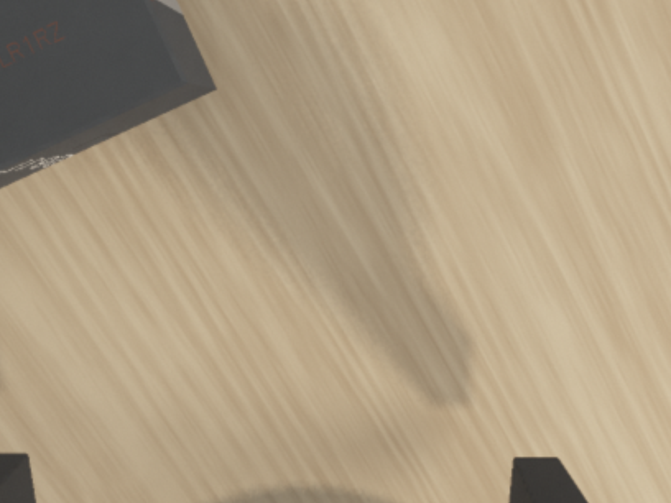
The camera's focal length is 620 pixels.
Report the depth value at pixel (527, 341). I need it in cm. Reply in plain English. 15 centimeters, roughly.
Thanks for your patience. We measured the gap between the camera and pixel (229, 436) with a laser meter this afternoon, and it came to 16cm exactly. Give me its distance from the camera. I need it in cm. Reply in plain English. The depth is 16 centimeters.
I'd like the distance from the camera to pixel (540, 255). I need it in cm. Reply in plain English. The camera is 14.7 centimeters from pixel (540, 255).
